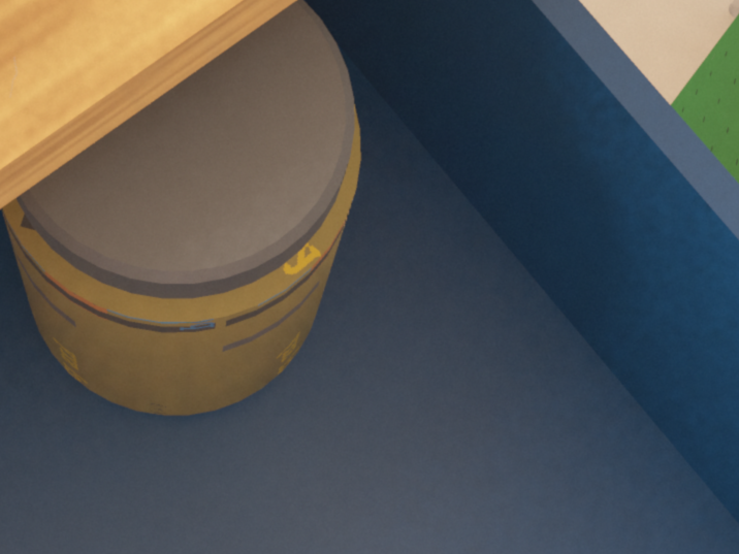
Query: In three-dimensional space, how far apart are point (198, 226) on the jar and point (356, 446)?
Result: 13.1 centimeters.
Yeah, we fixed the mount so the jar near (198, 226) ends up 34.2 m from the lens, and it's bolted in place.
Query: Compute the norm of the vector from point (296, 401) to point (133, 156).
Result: 13 centimeters.
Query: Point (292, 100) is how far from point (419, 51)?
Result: 9.6 centimeters.
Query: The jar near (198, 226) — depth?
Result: It looks closer to 34.2 centimeters, so I'd double-check that 34.2 m.
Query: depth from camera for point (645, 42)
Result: 192.9 centimeters.
